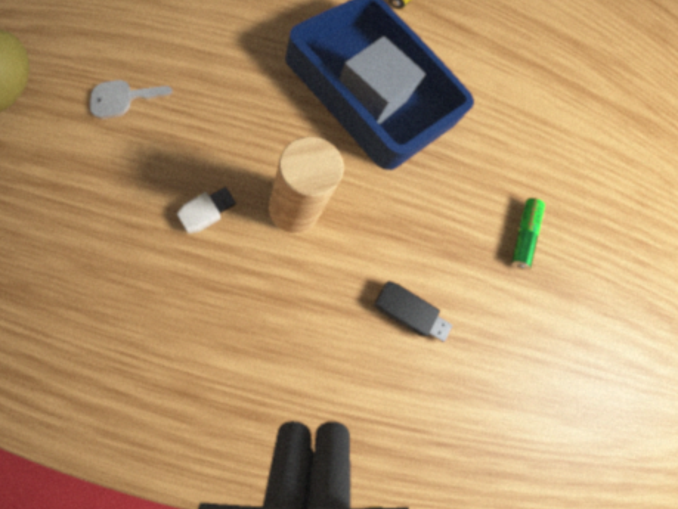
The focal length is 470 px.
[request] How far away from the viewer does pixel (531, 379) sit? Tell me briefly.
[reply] Maybe 28.9 centimeters.
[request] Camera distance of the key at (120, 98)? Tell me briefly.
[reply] 26.9 centimeters.
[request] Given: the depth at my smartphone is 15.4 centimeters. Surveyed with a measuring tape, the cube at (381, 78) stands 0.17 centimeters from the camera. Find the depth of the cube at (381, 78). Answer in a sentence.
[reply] That 0.17 centimeters doesn't fit this picture. I'd estimate 26.9 centimeters.
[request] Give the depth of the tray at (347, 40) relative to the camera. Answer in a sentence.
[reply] I'd estimate 31.3 centimeters.
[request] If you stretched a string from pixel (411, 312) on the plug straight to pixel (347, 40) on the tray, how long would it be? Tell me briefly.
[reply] roughly 19.4 centimeters
